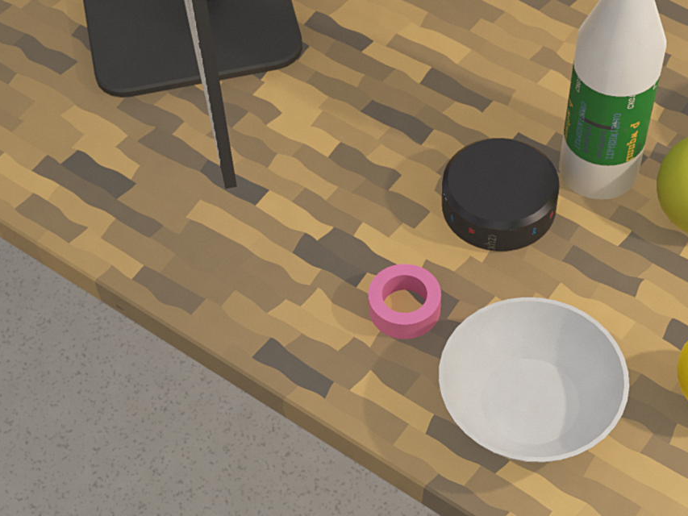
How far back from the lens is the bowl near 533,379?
94 cm

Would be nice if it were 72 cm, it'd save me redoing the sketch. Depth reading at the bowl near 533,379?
94 cm

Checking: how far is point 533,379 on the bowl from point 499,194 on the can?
14 cm

